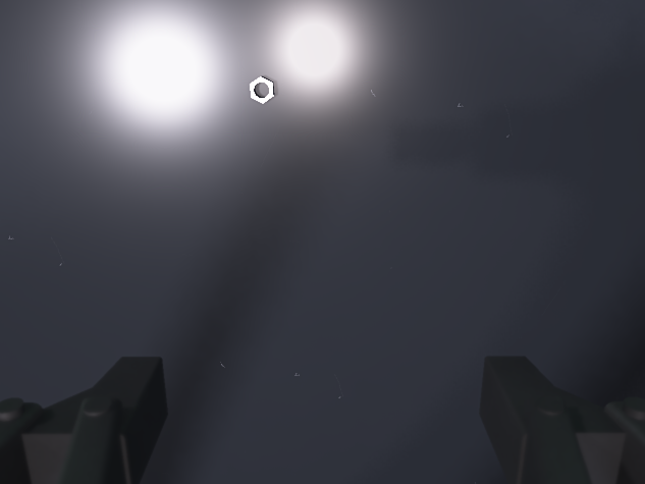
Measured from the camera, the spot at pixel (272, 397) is 41 cm away.
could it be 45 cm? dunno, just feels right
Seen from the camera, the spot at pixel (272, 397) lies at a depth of 41 cm.
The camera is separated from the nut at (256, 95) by 34 cm.
